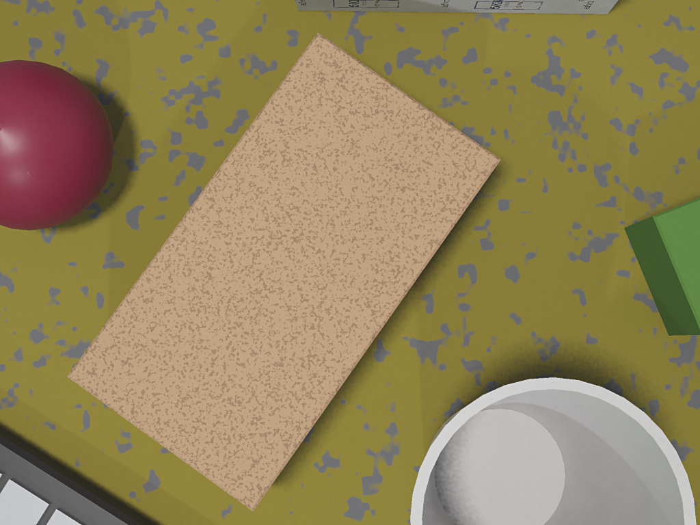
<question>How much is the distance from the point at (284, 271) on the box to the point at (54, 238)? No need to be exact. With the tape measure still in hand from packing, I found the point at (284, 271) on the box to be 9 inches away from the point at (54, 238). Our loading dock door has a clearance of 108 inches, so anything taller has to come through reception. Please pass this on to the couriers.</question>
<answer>It's 9 inches, as stated.</answer>
